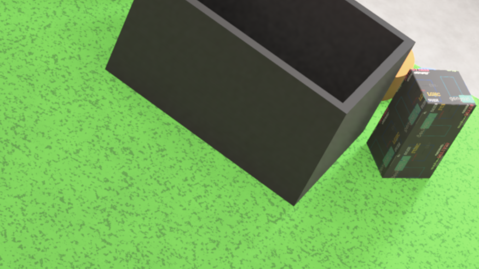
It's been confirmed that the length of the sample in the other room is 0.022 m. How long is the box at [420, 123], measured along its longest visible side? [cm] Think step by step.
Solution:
Distance ~ 199.3 cm
Edges: (388, 177), (453, 70)
Span in the image = sqrt((453 - 388)**2 + (177 - 70)**2) = 125 px
Focal length ~ 1530 px
Real span = distance * span in the image / focal length = 199.3 * 125 / 1530 = 16.3 cm
